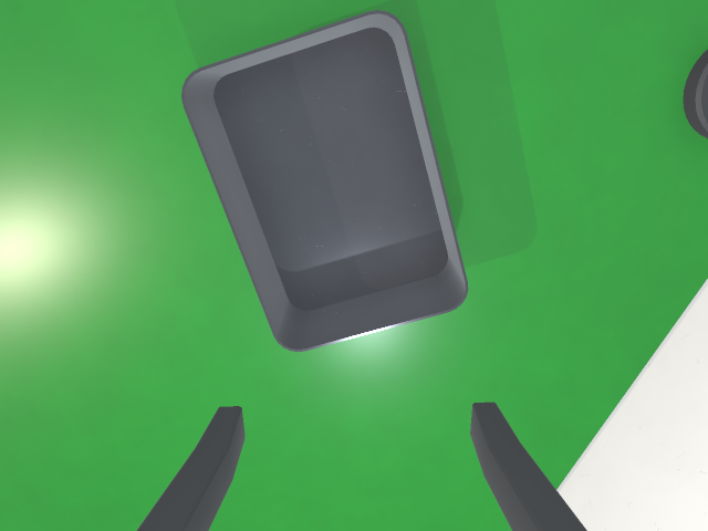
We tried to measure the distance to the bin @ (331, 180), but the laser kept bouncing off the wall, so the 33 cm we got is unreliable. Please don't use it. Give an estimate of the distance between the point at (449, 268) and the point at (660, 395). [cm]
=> Roughly 41.1 cm
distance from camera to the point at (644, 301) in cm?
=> Roughly 50.8 cm
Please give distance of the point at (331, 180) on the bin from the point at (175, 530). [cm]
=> Roughly 38.5 cm
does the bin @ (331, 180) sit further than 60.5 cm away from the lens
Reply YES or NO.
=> NO
